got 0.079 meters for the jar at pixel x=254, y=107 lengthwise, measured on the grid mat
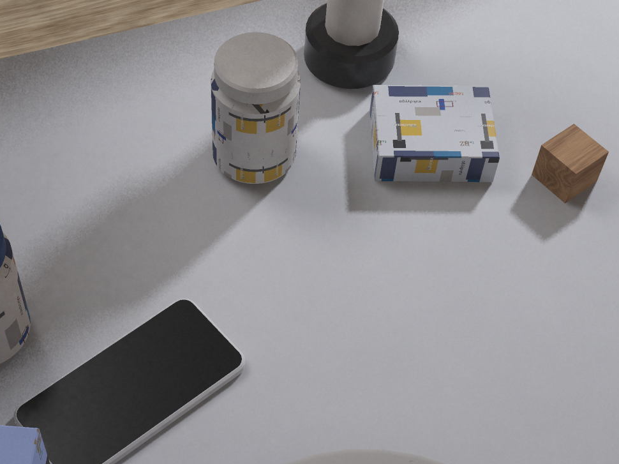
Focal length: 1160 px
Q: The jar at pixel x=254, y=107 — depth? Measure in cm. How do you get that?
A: Actual size ≈ 7.9 cm, as given
Edges: (255, 32), (255, 183)
Size in the image = 183 − 32 = 151 px
Distance = focal length × actual size / size in the image = 1160 × 7.9 / 151 = 60.7 cm
